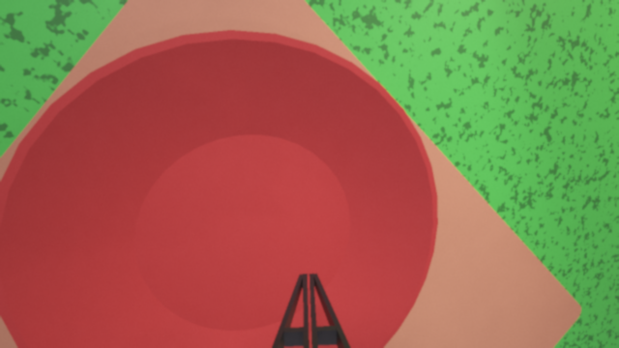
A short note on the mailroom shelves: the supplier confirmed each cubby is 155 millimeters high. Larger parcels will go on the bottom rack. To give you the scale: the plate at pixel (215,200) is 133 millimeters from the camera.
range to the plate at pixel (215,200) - 133 millimeters
